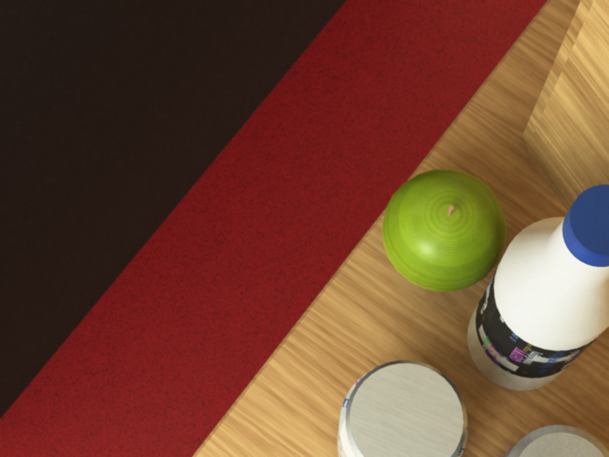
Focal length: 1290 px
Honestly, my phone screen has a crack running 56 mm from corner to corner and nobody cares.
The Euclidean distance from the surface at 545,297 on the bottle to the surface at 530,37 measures 262 mm.
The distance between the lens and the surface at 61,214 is 1353 mm.
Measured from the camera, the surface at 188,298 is 1655 mm away.
